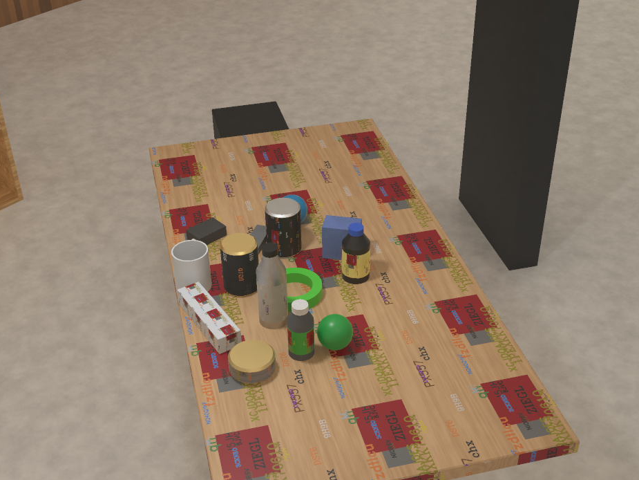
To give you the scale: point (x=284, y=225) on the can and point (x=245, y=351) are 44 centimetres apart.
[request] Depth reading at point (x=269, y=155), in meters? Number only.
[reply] 2.95
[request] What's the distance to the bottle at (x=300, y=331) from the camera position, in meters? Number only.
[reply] 2.09
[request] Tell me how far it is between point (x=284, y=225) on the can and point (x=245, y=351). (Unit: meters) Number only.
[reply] 0.44
